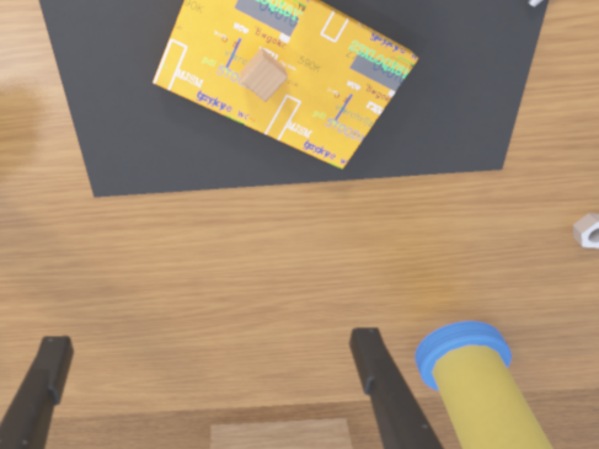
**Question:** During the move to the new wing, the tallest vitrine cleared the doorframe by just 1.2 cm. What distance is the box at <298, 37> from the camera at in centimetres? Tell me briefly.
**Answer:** Somewhere near 31.9 centimetres.

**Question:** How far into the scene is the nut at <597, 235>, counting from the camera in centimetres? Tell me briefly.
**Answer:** Roughly 46.5 centimetres.

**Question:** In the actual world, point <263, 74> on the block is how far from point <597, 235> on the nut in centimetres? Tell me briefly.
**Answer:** Close to 33.4 centimetres.

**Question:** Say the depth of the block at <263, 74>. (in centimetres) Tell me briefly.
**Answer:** 30.8 centimetres.

